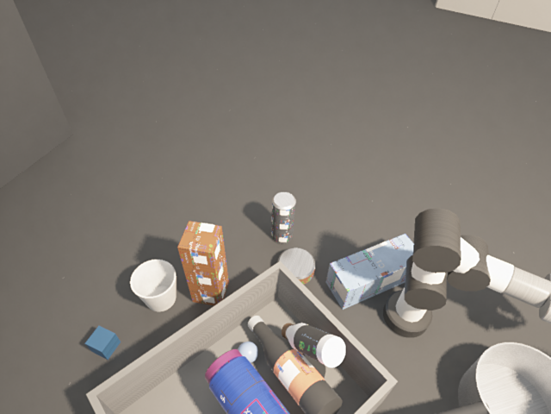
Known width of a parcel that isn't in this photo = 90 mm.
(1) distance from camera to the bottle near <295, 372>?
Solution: 693 mm
